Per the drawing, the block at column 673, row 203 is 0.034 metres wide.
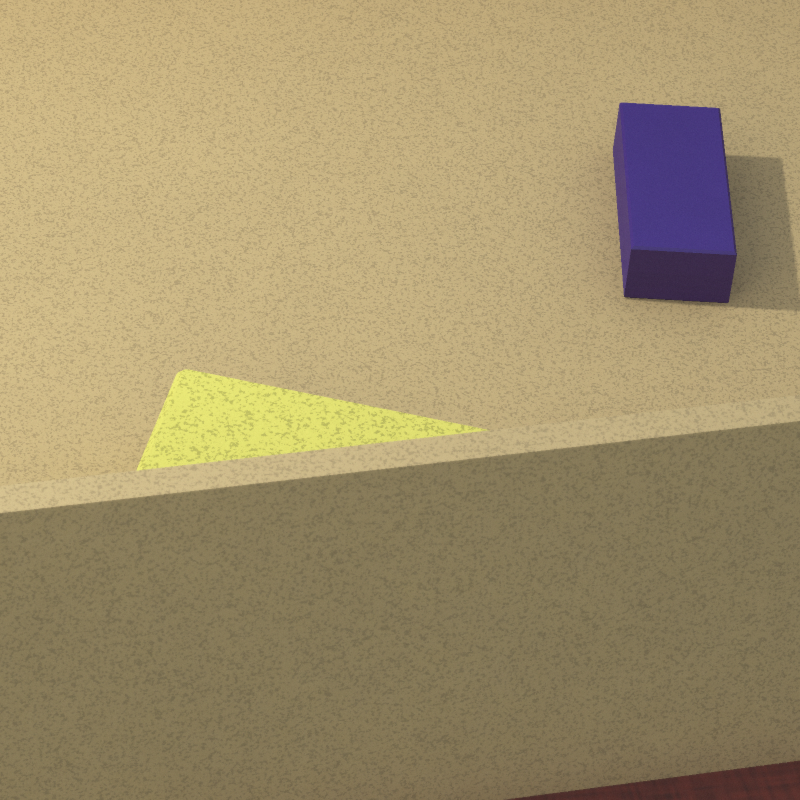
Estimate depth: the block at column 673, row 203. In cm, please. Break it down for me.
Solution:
Actual span = 3.4 cm (as stated)
Edges: (617, 206), (729, 198)
Span in the image = sqrt((729 - 617)^2 + (206 - 198)^2) = 112 px
Focal length ≈ 3670 px
Distance = focal length * actual span / span in the image = 3670 * 3.4 / 112 = 111.4 cm
